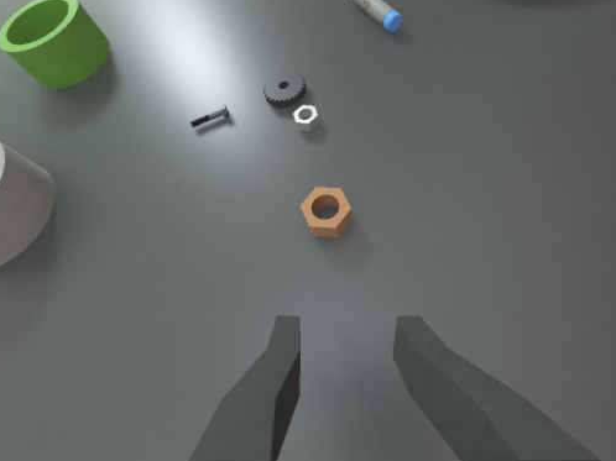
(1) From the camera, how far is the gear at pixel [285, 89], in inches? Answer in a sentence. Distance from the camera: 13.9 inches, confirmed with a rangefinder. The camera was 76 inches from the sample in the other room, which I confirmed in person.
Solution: The distance from the camera to the gear at pixel [285, 89] is 13.9 inches.
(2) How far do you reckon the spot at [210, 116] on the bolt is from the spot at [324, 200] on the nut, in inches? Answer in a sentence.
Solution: The direct distance between the spot at [210, 116] on the bolt and the spot at [324, 200] on the nut works out to 7 inches.
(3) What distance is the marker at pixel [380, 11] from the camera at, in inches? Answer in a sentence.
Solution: The marker at pixel [380, 11] has a depth from the camera of 14.6 inches.
